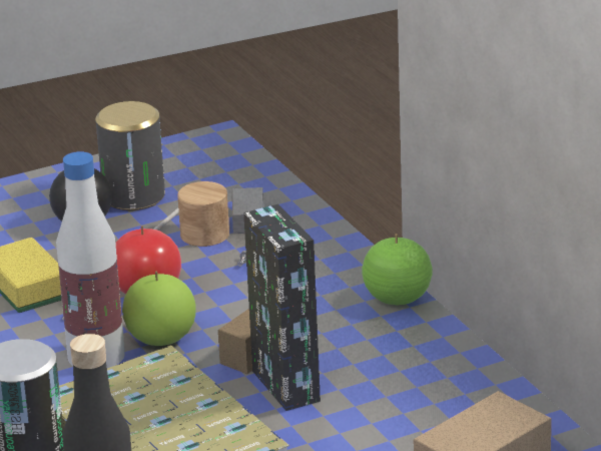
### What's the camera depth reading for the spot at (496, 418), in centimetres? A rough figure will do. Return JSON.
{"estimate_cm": 219}

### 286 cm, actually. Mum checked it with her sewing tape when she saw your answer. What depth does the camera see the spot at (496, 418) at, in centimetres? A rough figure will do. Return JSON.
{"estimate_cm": 286}

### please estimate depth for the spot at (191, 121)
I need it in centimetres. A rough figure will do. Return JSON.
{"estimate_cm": 606}

